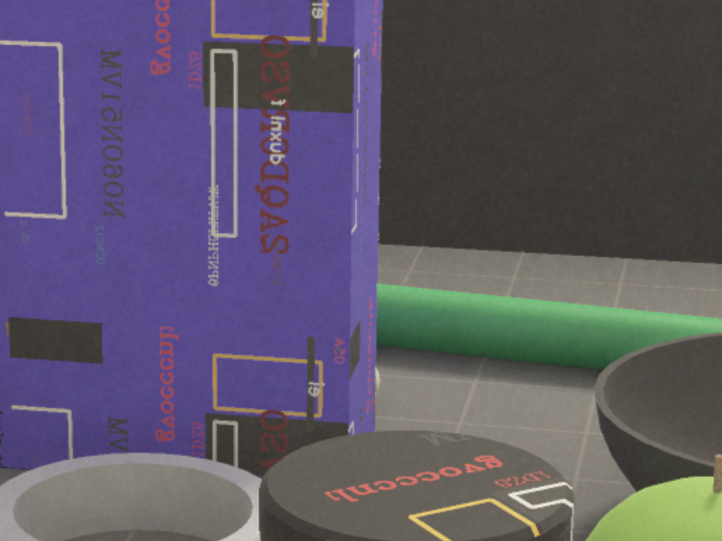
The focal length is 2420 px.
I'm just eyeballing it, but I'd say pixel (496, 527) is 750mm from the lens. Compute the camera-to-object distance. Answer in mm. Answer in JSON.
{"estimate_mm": 571}
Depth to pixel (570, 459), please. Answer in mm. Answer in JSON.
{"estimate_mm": 871}
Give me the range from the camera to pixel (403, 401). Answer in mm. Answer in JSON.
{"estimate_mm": 925}
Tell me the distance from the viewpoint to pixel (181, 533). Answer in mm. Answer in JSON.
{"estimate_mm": 800}
